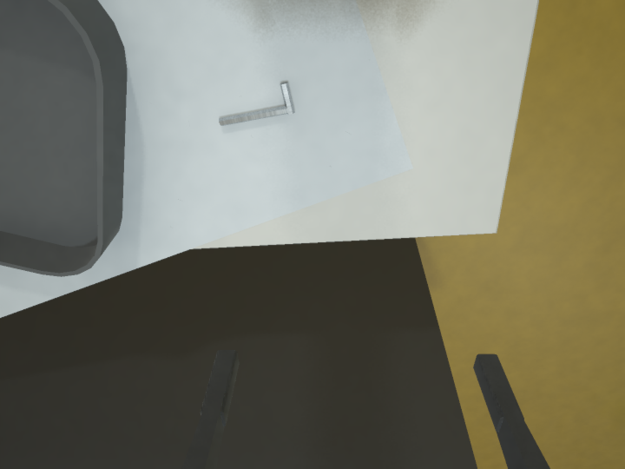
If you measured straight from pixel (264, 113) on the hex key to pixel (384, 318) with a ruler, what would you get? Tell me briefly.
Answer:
As the crow flies, pixel (264, 113) on the hex key to pixel (384, 318) is 55.6 cm.
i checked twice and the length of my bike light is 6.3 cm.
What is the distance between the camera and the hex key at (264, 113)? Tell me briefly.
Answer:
The depth of the hex key at (264, 113) is 35.4 cm.
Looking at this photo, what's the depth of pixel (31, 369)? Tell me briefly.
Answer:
Relative to the camera, pixel (31, 369) sits at a depth of 79.1 cm.
